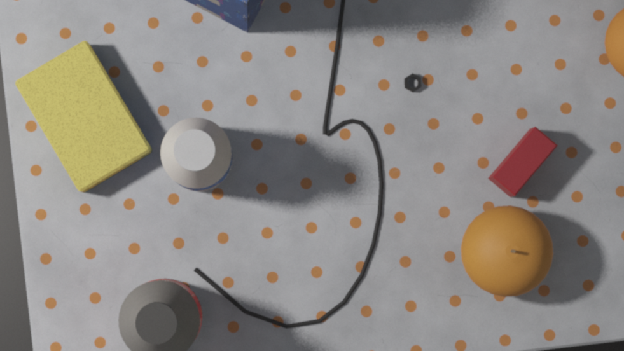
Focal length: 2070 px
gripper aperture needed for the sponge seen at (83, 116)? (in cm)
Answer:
Roughly 7 centimeters
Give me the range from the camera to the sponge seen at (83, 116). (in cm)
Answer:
Roughly 161 centimeters
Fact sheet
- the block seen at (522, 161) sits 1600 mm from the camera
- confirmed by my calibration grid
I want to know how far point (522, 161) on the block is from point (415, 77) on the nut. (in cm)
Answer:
Roughly 11 centimeters
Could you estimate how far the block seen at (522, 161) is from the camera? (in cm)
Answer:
160 centimeters
